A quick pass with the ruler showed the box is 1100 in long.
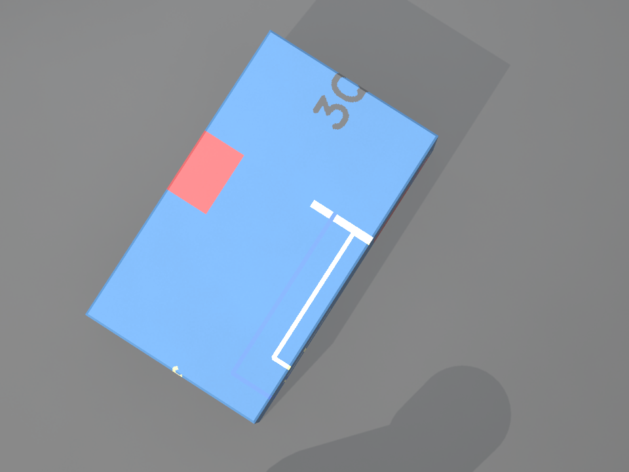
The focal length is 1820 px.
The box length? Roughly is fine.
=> I think there's been a mix-up: it looks like 5 in, not 1100 in.
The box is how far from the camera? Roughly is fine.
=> Roughly 25 in.
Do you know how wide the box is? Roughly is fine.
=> Probably around 3 in.
